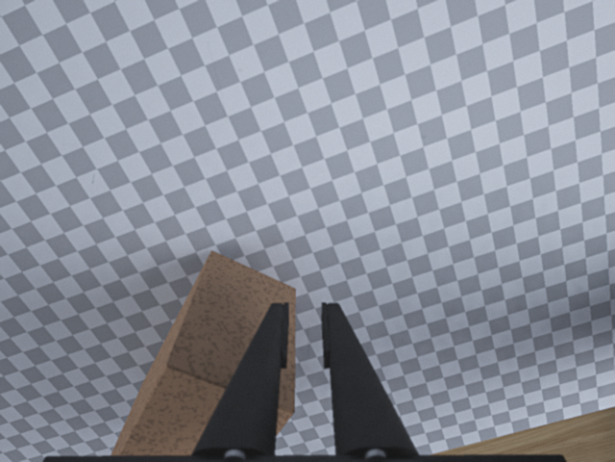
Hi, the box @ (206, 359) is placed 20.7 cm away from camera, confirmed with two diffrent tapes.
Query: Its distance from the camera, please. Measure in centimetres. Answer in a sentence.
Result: That's 20.7 cm.
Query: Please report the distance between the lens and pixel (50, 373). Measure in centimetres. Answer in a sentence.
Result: The camera is 34.3 cm from pixel (50, 373).
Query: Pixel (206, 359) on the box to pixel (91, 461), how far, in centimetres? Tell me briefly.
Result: Straight line: 7.8 cm.
